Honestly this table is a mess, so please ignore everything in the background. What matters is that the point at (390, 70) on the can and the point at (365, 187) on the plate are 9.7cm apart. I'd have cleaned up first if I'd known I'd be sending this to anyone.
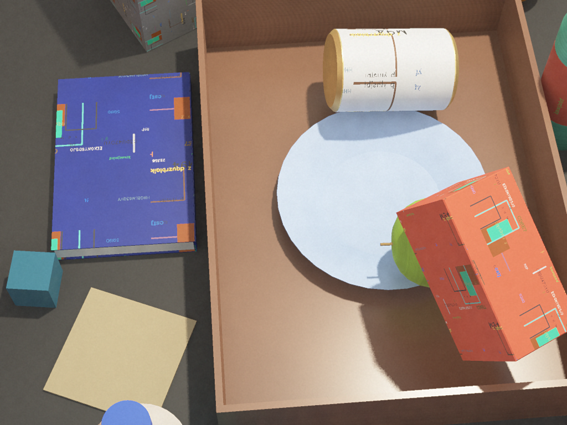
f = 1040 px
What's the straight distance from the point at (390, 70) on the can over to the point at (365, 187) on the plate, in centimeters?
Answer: 9.7 centimeters
